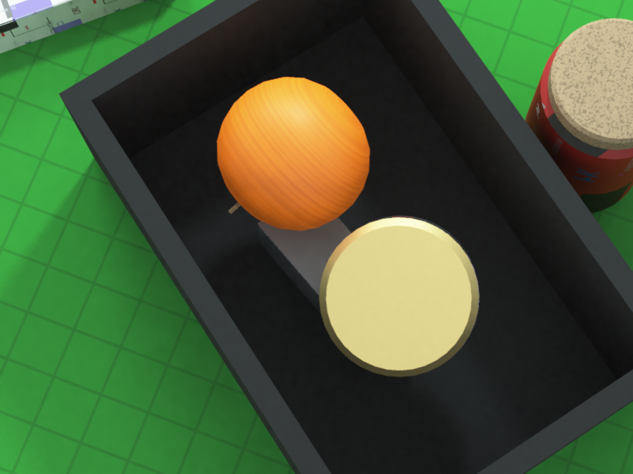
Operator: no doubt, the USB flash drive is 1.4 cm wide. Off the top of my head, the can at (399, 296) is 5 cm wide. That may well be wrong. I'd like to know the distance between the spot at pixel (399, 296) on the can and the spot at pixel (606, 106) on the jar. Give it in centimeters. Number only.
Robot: 14.7
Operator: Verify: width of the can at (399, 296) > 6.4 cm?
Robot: yes
